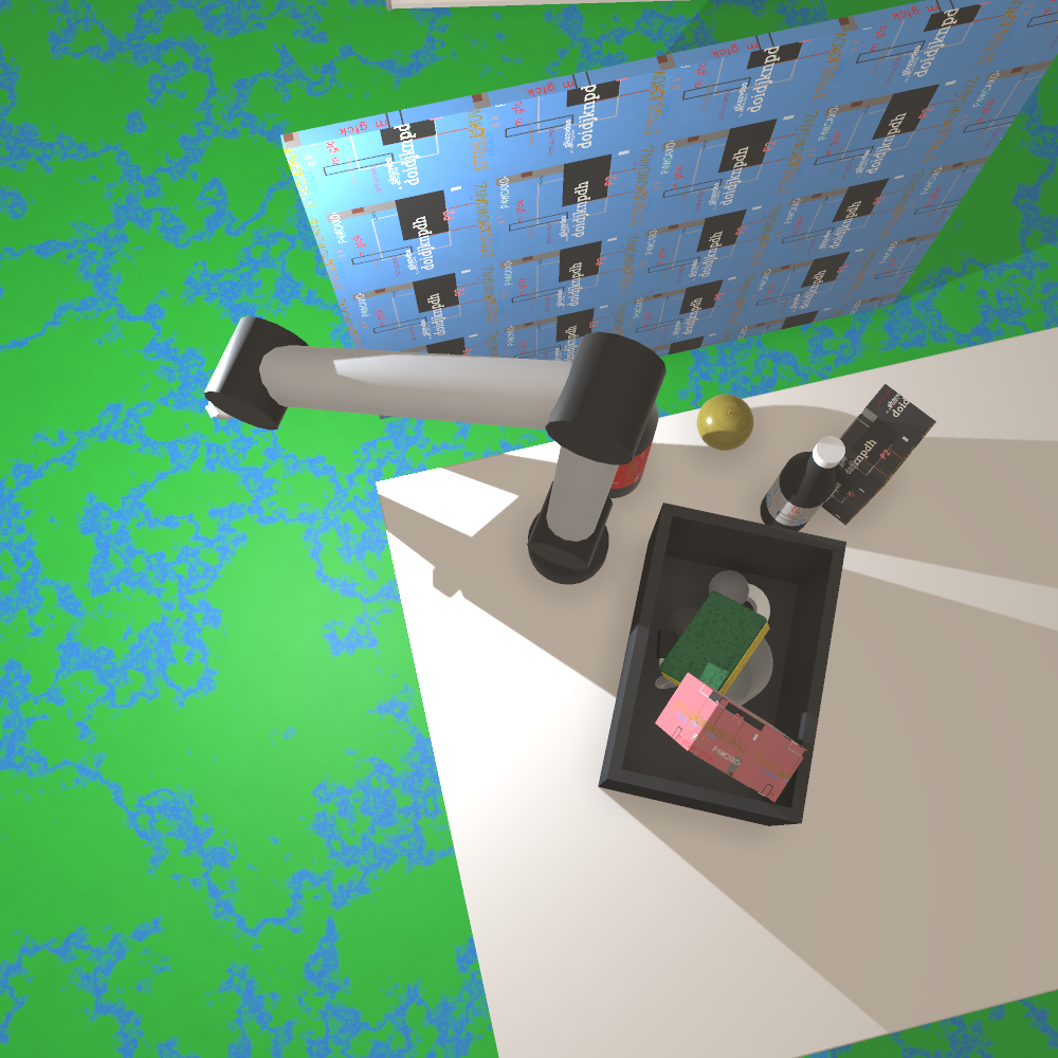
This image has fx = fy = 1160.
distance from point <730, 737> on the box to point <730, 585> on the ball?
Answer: about 24.8 centimeters
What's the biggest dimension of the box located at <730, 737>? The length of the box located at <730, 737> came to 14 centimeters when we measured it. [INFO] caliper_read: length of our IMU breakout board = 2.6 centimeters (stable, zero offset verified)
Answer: 14 centimeters
